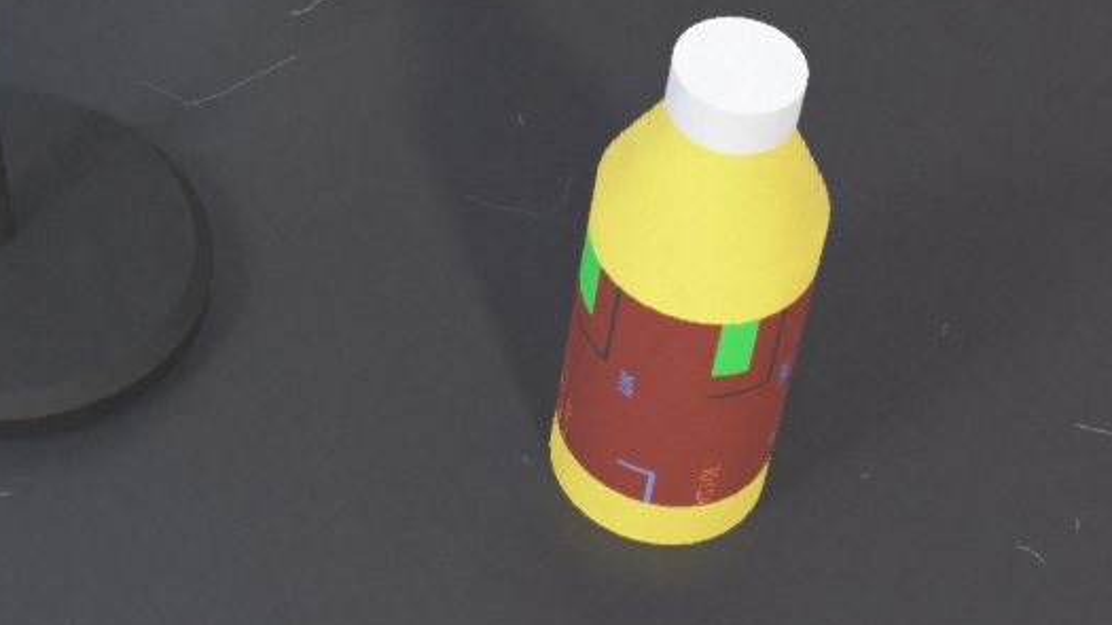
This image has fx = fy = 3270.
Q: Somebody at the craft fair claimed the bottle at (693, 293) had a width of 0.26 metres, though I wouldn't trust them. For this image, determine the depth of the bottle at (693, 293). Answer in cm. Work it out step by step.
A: True span ≈ 5.2 cm
Endpoints: (583, 259), (808, 301)
Apparent span = √((808 − 583)² + (301 − 259)²) = 229 px
Depth = focal length × true span / apparent span = 3270 × 5.2 / 229 = 74.3 cm
